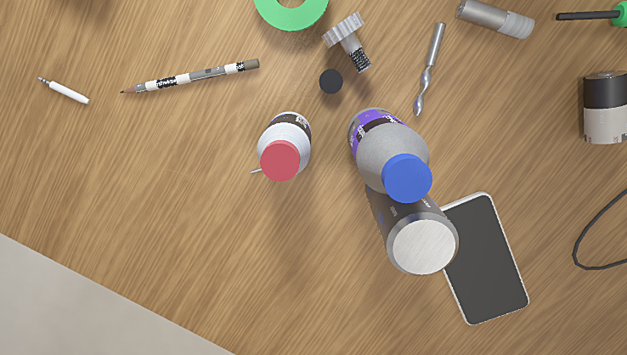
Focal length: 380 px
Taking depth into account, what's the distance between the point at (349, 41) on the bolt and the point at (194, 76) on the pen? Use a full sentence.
The Euclidean distance from the point at (349, 41) on the bolt to the point at (194, 76) on the pen measures 15.3 cm.
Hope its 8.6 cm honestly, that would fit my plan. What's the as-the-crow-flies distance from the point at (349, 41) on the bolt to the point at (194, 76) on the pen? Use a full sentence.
The straight-line distance between the point at (349, 41) on the bolt and the point at (194, 76) on the pen is 15.3 cm.
